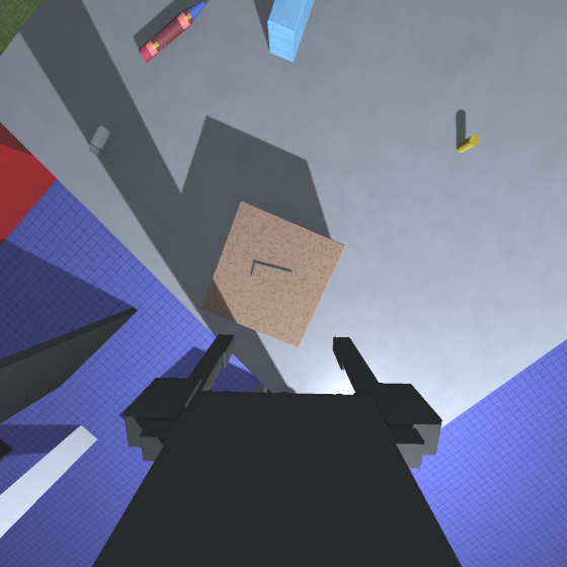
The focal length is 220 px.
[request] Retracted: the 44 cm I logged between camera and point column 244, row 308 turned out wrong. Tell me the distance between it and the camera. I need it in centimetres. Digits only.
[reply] 37.5
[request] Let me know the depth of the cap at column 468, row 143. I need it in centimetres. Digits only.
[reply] 38.9
